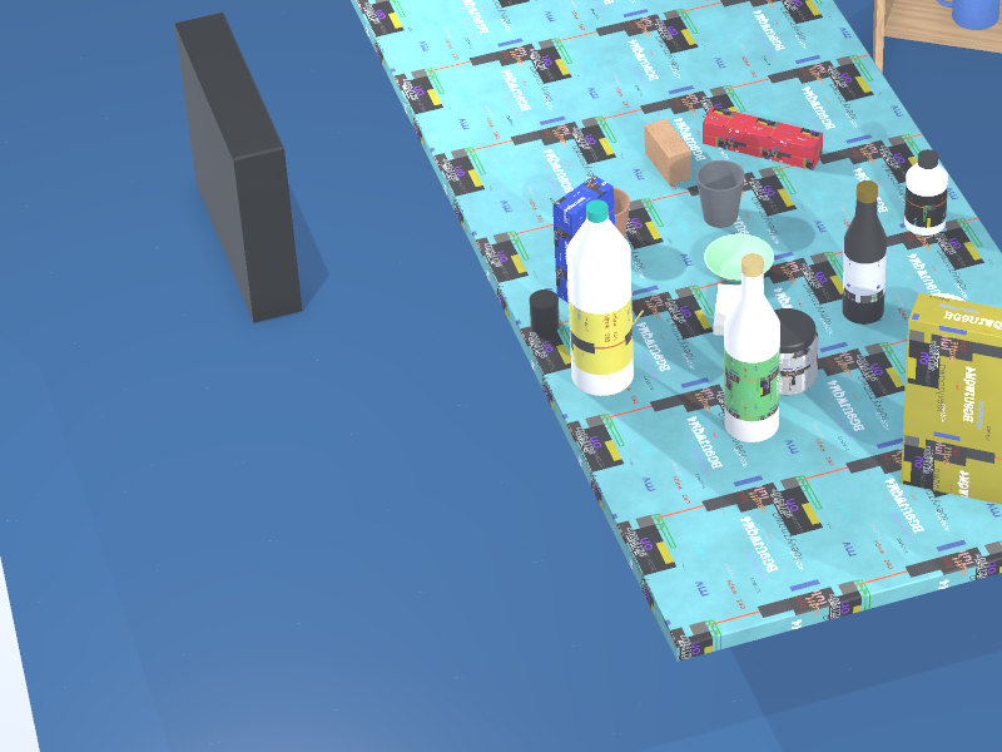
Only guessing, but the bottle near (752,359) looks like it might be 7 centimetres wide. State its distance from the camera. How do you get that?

Real size: about 7.5 cm
Edge pixels: (724, 347), (779, 347)
Size in the image = 779 - 724 = 55 px
Focal length: about 3530 px
Distance = focal length * real size / size in the image = 3530 * 7.5 / 55 = 481.4 cm
